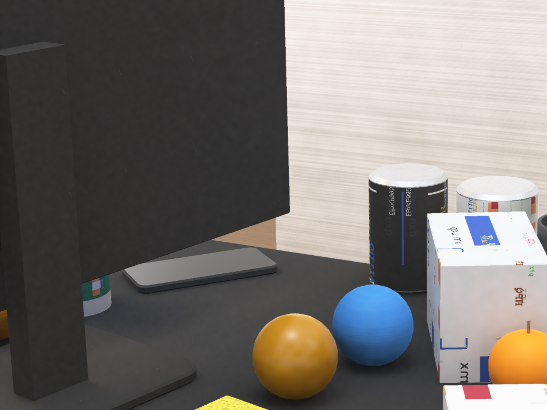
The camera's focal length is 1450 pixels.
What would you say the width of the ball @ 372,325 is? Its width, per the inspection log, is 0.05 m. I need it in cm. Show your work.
Real span = 5.0 cm (your figure)
So the width is 5.0 cm.
